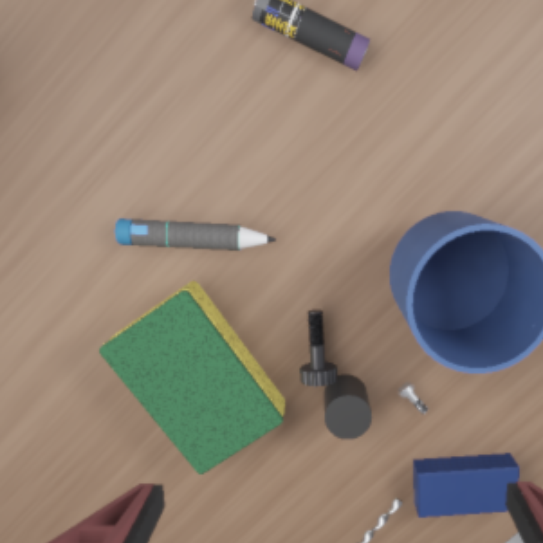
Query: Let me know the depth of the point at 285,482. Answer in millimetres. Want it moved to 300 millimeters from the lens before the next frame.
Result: Maybe 453 millimeters.
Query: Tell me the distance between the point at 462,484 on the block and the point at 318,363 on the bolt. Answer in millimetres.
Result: 126 millimeters or so.
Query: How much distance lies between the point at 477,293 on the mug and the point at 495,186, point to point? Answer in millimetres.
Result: About 67 millimeters.
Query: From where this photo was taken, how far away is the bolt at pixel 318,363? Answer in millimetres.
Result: It's 420 millimeters away.
